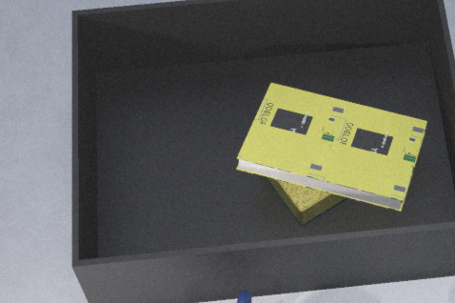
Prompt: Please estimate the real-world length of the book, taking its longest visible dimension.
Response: Estimated 0.18 m.

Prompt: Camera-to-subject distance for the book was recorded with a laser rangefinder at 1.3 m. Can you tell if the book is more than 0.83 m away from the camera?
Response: Yes

